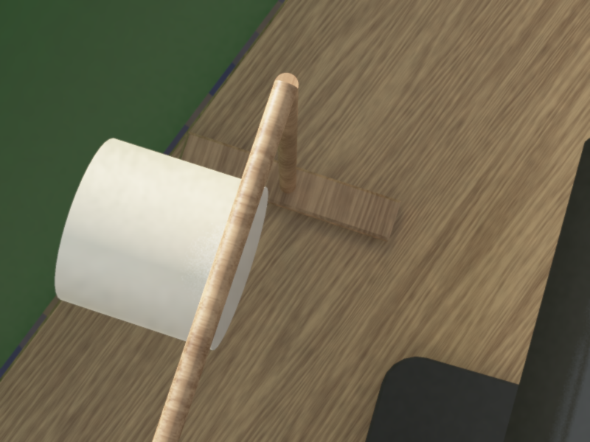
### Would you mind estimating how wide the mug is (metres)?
About 0.076 metres

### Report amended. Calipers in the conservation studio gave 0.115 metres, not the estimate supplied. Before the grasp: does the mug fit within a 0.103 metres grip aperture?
No

